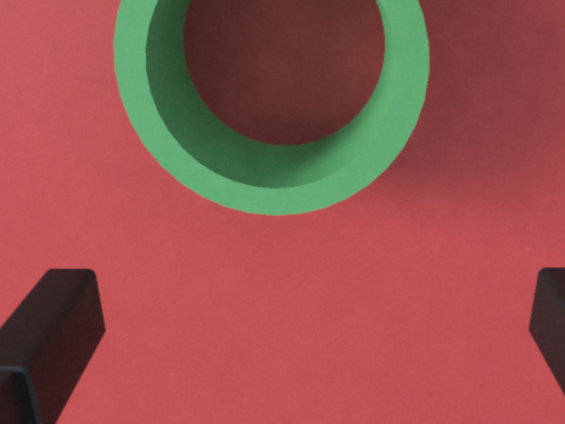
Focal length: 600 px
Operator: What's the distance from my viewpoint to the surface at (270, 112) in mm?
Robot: roughly 236 millimeters
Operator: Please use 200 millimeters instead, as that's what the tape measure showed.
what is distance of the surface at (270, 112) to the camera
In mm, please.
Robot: 200 millimeters
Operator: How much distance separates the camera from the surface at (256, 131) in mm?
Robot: roughly 203 millimeters
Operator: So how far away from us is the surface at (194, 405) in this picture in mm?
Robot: roughly 252 millimeters
